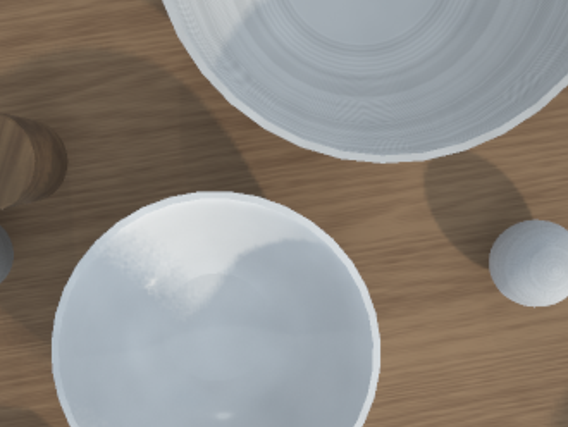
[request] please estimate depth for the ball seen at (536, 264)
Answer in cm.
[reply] about 32.7 centimeters
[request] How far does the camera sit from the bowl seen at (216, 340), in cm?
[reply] about 35.3 centimeters
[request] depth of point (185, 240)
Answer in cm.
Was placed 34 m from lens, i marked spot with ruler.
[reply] It looks closer to 33.9 centimeters, so I'd double-check that 34 m.
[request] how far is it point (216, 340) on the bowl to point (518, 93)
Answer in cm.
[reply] about 17.4 centimeters
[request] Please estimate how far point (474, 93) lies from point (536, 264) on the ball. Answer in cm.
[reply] about 7.8 centimeters
